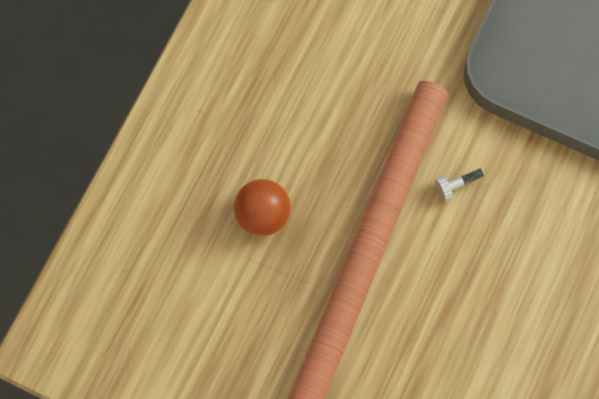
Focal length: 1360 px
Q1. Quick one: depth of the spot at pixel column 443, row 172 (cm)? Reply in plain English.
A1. Roughly 103.9 cm.

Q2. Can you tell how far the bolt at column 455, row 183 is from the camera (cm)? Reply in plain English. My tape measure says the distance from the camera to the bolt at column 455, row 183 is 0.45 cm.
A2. About 102.2 cm, going by the photo. Is 0.45 cm a typo?

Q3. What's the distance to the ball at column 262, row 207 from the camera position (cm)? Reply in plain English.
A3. 98.6 cm from the camera.

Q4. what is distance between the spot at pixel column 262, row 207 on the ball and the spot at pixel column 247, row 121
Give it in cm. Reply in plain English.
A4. It comes to 9.2 cm.

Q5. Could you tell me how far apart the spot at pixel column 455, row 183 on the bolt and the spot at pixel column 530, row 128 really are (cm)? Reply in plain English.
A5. Straight line: 7.7 cm.

